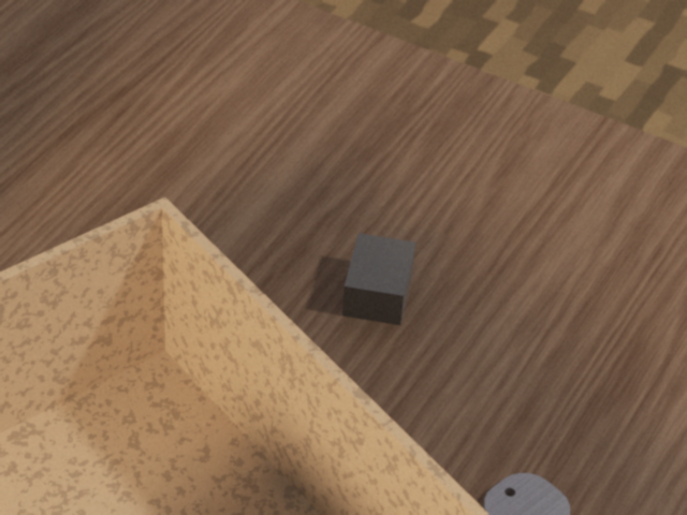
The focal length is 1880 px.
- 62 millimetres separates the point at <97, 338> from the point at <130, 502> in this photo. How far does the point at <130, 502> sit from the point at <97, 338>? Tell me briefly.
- I'll go with the given 62 millimetres.
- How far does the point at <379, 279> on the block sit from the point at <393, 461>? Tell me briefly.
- 139 millimetres
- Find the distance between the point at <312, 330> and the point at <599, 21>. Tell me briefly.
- Straight line: 1477 millimetres.
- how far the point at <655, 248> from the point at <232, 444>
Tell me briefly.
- Straight line: 201 millimetres.
